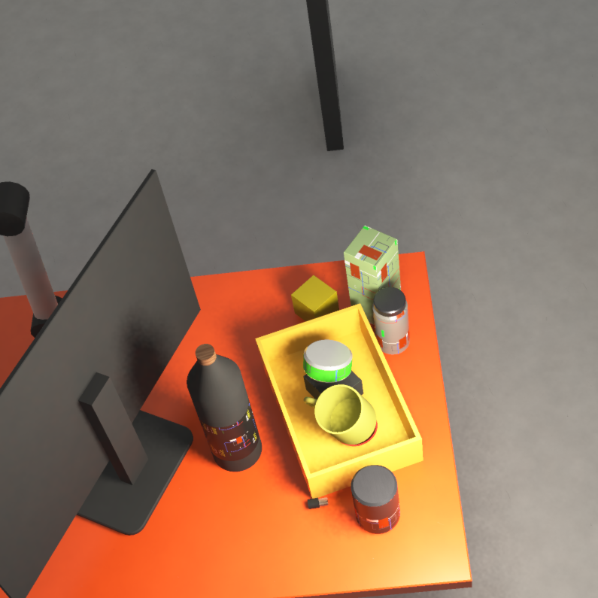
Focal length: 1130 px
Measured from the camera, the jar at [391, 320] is 197 centimetres away.
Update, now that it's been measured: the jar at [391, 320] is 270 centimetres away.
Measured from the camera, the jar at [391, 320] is 270 centimetres away.
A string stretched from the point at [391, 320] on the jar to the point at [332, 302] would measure 23 centimetres.
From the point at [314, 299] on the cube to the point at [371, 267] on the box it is 23 centimetres.
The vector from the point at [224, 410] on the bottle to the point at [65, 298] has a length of 44 centimetres.
